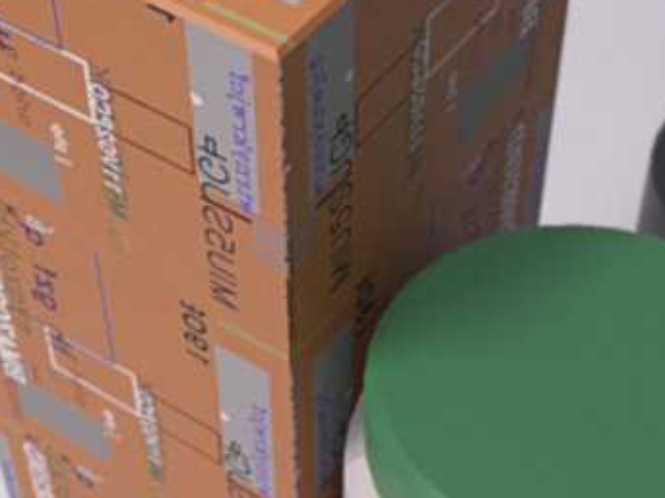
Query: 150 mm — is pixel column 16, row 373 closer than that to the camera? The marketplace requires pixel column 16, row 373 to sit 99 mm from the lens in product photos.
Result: Nope.
